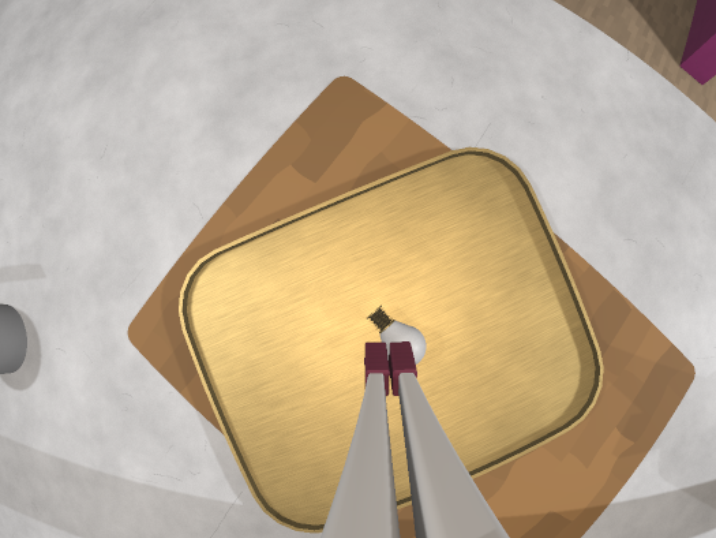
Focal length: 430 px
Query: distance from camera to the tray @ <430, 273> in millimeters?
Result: 303 millimetres.
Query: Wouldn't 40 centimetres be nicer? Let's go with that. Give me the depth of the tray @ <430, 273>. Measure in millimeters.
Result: 303 millimetres.
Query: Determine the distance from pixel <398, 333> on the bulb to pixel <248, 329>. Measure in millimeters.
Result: 109 millimetres.
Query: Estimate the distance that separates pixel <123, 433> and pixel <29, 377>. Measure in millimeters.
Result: 115 millimetres.
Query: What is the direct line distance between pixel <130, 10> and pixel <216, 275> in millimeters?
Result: 296 millimetres.
